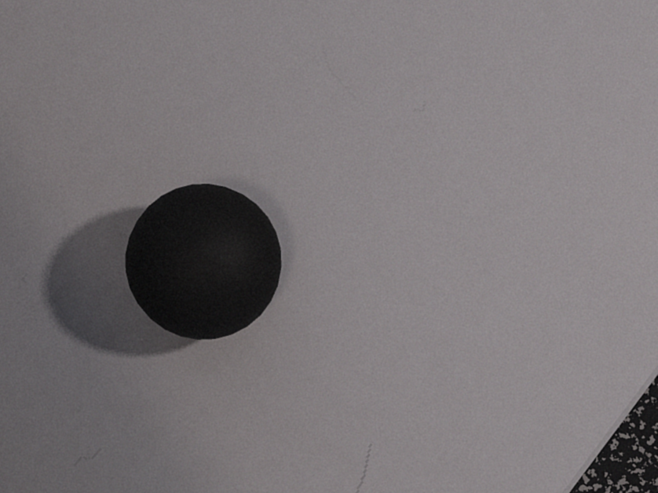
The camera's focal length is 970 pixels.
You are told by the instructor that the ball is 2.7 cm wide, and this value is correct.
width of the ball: 2.7 cm.
